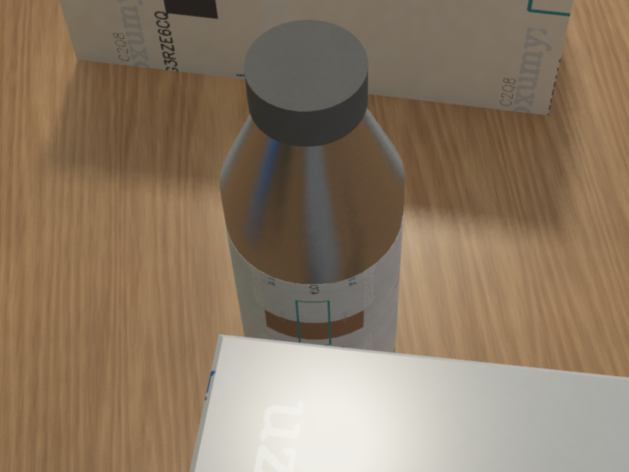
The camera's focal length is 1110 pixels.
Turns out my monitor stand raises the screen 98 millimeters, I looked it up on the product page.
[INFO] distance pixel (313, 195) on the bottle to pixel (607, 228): 175 millimeters
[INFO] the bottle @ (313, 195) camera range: 279 millimeters
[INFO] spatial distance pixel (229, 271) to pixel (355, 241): 127 millimeters
